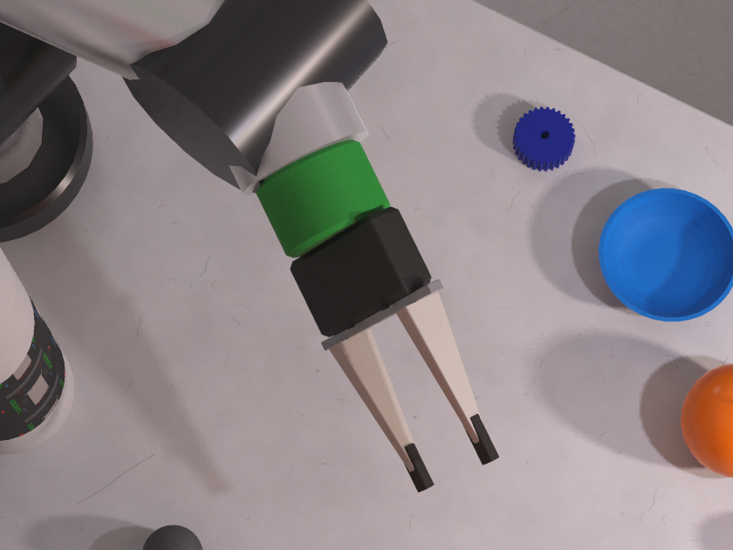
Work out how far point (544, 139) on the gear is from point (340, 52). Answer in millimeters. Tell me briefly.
The segment joining point (544, 139) on the gear and point (340, 52) has a length of 259 mm.
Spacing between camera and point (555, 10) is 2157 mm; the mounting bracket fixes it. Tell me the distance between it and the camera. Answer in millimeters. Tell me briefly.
Along the camera's viewing axis, point (555, 10) is 2157 mm out.
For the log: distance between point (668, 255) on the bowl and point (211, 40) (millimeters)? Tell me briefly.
Point (668, 255) on the bowl and point (211, 40) are 392 mm apart.
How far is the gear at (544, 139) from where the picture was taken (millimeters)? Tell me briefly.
Along the camera's viewing axis, the gear at (544, 139) is 1313 mm out.
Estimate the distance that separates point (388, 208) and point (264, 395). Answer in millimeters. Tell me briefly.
Measured point to point, point (388, 208) and point (264, 395) are 230 mm apart.
